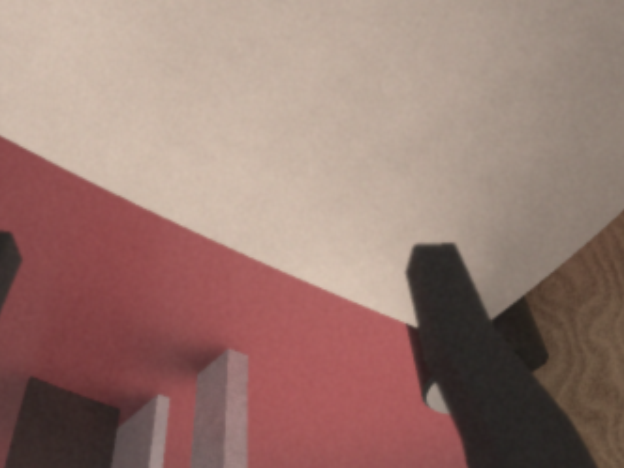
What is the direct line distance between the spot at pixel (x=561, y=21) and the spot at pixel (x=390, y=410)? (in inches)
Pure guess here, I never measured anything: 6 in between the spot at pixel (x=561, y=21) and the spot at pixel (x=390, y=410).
86.5 in.
